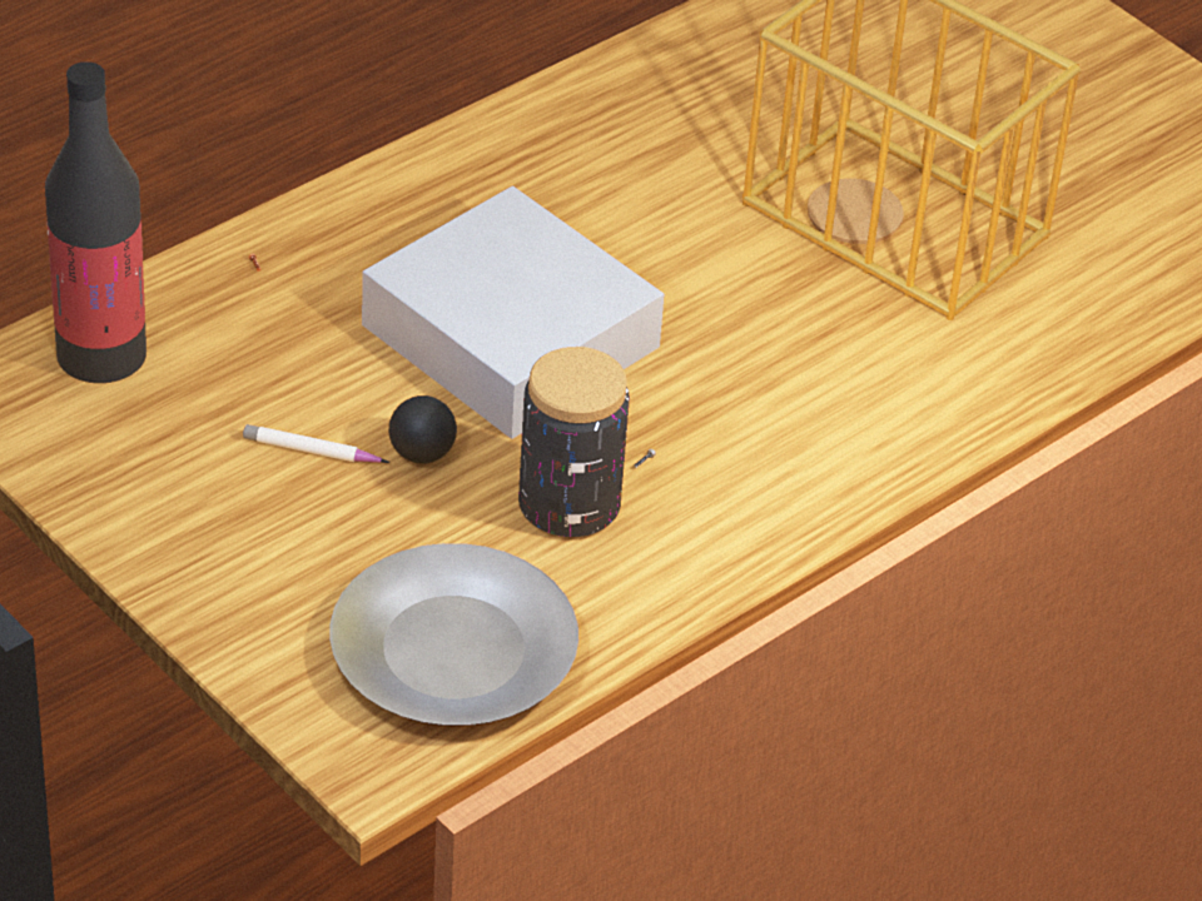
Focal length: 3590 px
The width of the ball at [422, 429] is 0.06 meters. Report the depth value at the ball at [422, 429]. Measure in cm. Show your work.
Physical size ≈ 6.0 cm (your figure)
Endpoints: (388, 429), (456, 429)
Apparent size = 456 − 388 = 68 px
Distance from the camera = focal length × physical size / apparent size = 3590 × 6.0 / 68 = 316.8 cm
